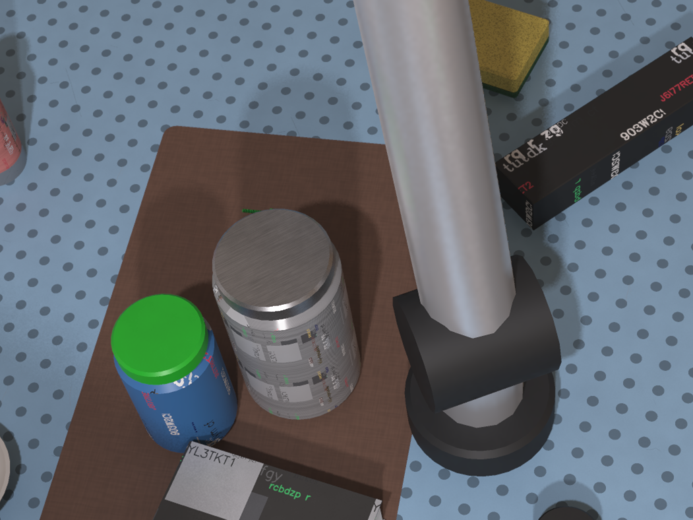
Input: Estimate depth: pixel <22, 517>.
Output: The camera is 100.7 cm from pixel <22, 517>.
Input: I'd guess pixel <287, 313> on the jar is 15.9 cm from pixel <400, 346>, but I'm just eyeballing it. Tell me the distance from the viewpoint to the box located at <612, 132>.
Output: I'd estimate 108.6 cm.
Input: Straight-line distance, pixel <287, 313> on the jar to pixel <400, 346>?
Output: Around 16.3 cm.
